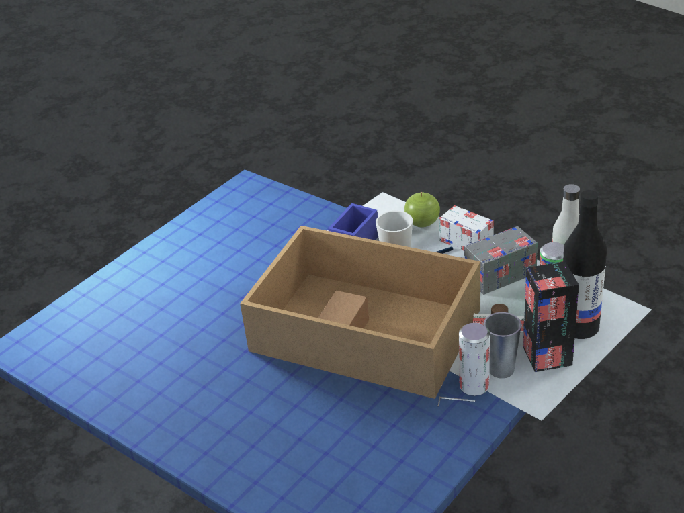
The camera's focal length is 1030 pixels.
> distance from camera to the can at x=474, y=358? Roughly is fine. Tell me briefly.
Looks like 1.8 m.
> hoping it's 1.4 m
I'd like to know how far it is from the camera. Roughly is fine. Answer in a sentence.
I'd estimate 1.8 m.
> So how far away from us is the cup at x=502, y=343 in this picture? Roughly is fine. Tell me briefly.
Maybe 1.8 m.
